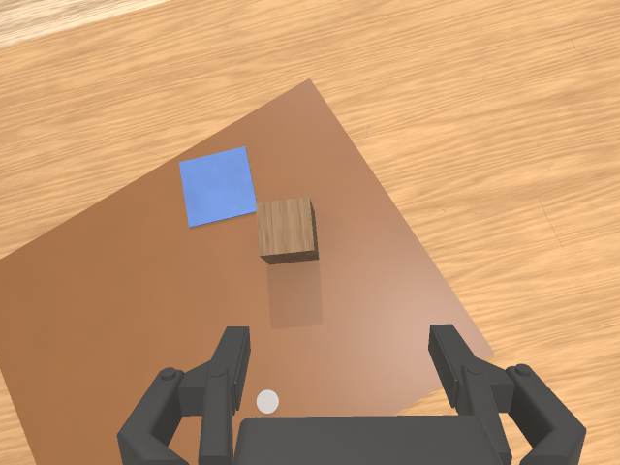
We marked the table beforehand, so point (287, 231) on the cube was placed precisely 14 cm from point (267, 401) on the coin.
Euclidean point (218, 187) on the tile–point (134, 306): 13 cm
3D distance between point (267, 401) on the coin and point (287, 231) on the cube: 14 cm
